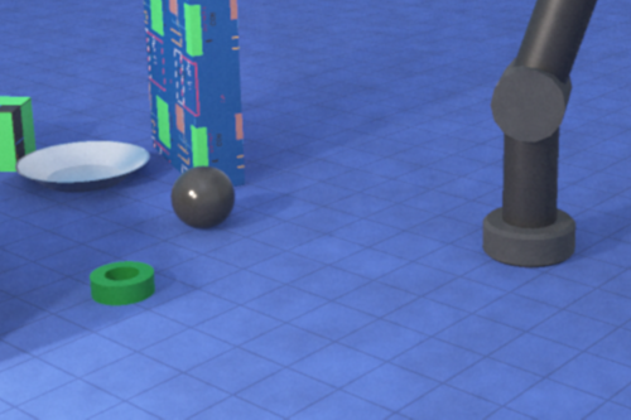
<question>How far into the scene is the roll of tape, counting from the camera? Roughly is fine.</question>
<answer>1.13 m.</answer>
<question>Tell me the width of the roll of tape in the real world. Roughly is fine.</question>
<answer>0.06 m.</answer>
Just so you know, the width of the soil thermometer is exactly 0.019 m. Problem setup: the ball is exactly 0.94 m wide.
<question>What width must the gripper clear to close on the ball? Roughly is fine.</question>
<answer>It looks closer to 0.06 m, so I'd double-check that 0.94 m.</answer>
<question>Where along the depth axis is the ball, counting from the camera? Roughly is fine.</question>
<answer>1.27 m.</answer>
